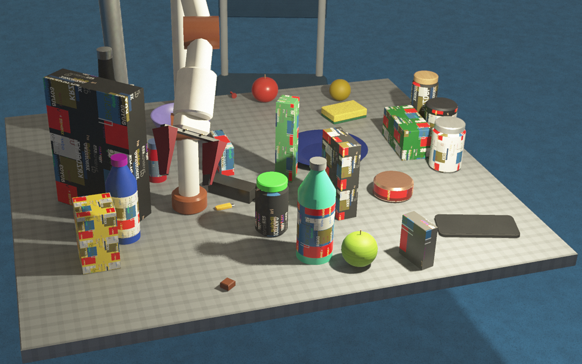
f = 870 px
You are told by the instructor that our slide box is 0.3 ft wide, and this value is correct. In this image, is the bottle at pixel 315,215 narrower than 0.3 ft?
Yep.

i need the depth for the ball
~7.4 ft.

